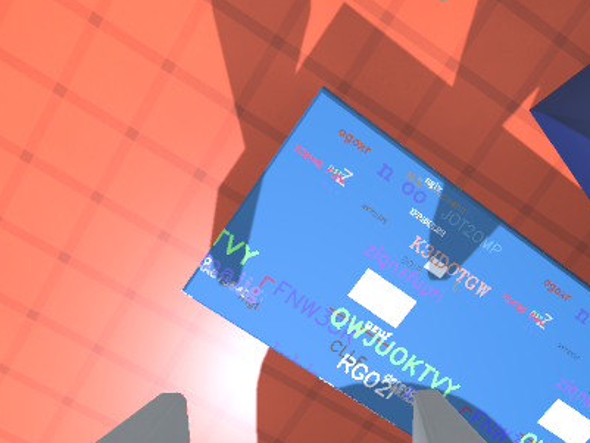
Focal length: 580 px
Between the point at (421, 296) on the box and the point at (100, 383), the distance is 11.7 cm.
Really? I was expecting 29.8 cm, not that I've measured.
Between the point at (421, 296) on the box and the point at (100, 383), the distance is 11.7 cm.
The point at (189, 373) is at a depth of 20.1 cm.
